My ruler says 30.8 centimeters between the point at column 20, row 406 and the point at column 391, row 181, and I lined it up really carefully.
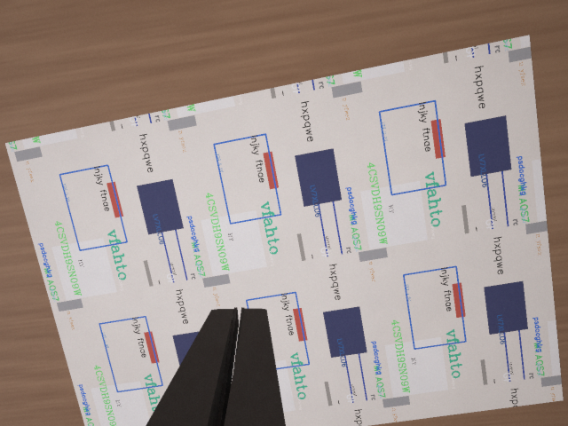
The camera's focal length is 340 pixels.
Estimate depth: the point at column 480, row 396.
approximately 23.2 centimeters
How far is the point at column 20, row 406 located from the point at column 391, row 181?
30.8 centimeters
